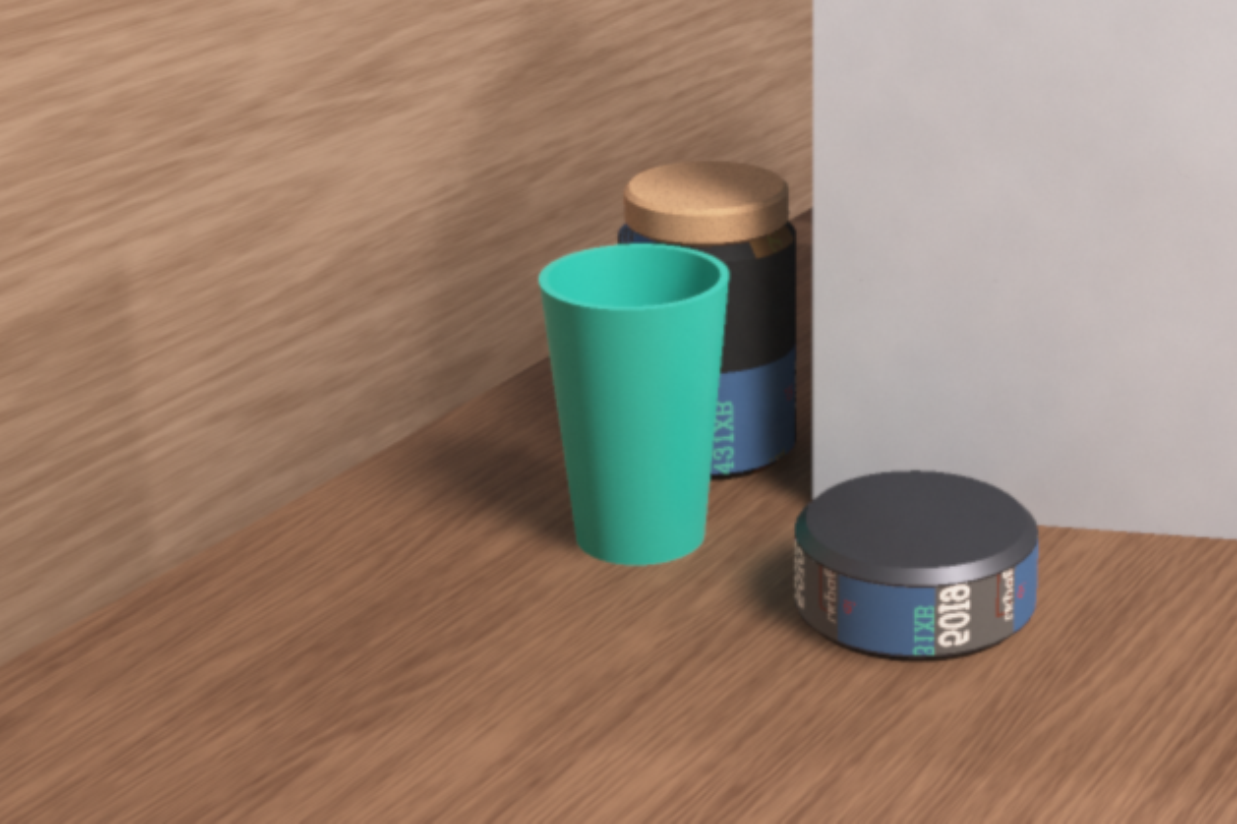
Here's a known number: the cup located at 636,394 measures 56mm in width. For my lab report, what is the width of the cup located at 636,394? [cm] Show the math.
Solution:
Real size ≈ 5.6 cm, as given
Answer: 5.6 cm
